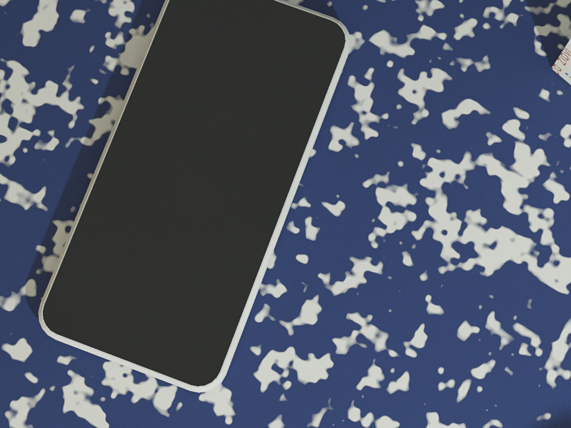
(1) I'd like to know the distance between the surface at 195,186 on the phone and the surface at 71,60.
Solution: 75 millimetres
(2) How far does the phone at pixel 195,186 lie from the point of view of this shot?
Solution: 492 millimetres
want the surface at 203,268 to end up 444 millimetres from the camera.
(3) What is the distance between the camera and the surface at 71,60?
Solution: 510 millimetres
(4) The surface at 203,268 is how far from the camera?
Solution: 486 millimetres
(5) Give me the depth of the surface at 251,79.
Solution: 499 millimetres
